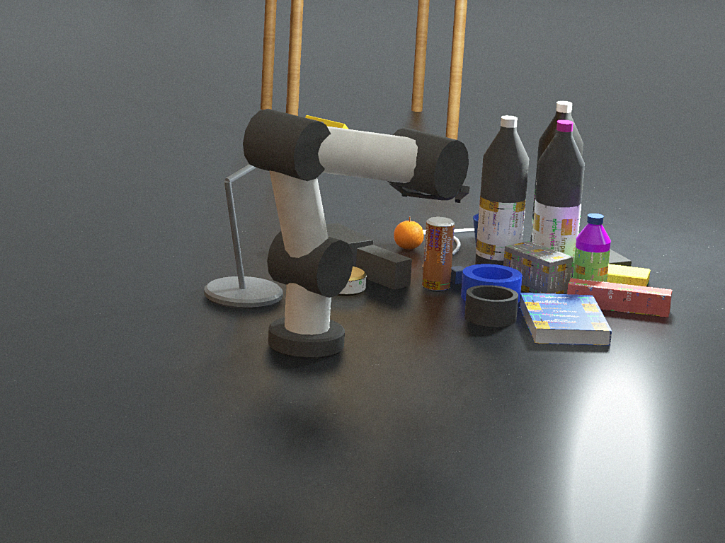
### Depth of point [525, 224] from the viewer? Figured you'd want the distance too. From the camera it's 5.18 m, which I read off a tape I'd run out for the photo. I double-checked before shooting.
Depth: 5.18 m.

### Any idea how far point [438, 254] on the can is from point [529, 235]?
Straight line: 0.52 m.

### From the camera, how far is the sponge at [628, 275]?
It's 4.75 m away.

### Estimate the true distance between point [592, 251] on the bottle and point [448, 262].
I get 0.3 m.

